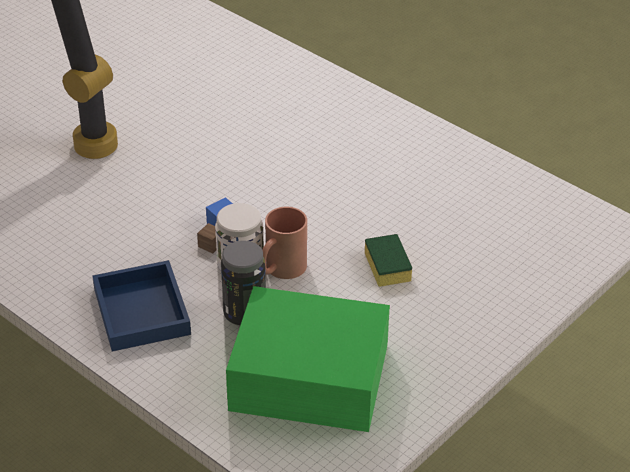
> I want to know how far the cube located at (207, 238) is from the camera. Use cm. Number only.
232
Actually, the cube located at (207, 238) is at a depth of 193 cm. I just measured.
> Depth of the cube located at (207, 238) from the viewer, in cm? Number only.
193
